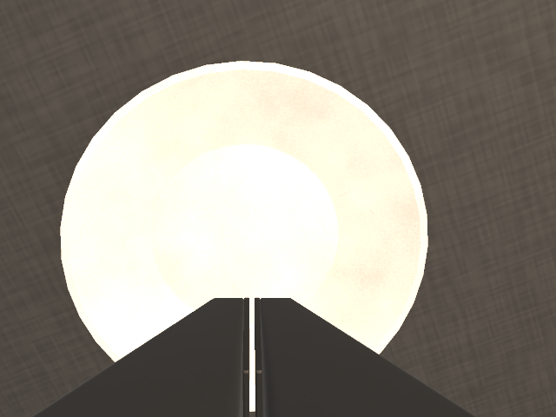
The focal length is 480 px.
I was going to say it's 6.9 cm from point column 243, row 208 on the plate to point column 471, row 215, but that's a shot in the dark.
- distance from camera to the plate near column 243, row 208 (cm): 21
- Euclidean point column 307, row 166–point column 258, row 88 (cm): 4.2
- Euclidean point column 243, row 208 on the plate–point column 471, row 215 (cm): 10.4
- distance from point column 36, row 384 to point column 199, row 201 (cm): 12.1
